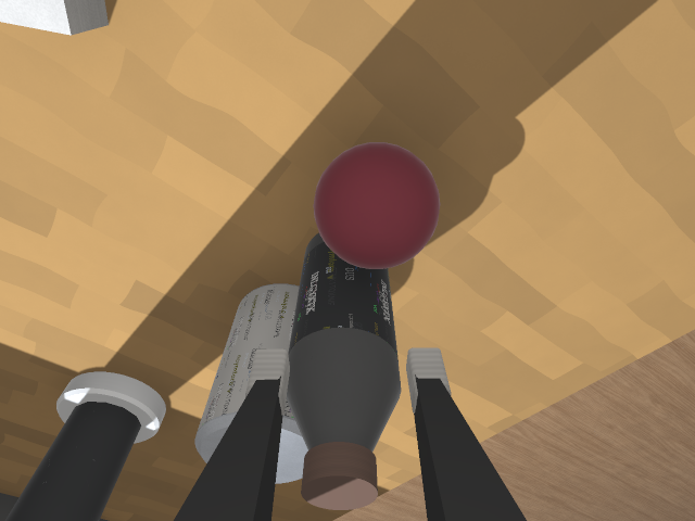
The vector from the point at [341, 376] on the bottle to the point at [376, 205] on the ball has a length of 77 mm.
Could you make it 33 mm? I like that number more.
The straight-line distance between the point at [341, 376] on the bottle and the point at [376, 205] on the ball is 77 mm.
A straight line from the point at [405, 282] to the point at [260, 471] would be 215 mm long.
